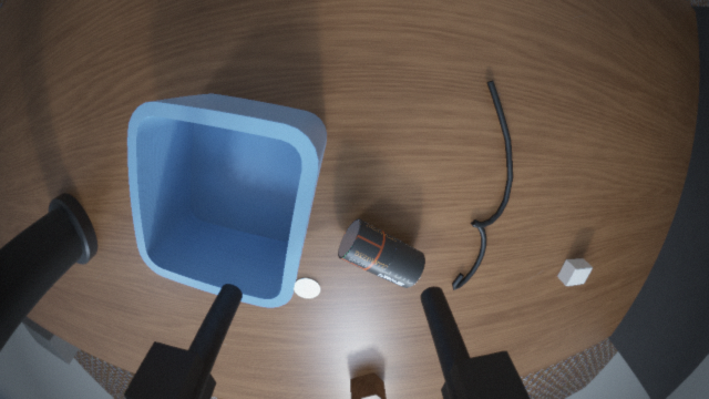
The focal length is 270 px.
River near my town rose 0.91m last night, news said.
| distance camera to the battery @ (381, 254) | 0.187m. |
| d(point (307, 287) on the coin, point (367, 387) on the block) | 0.178m. |
